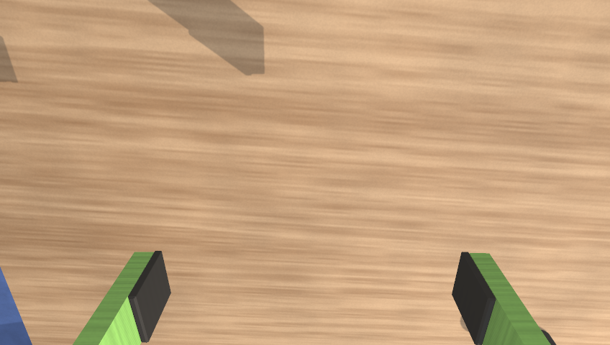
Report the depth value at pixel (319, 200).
Roughly 0.179 meters from the viewpoint.
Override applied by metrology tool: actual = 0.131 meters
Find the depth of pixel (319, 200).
0.131 meters from the camera.
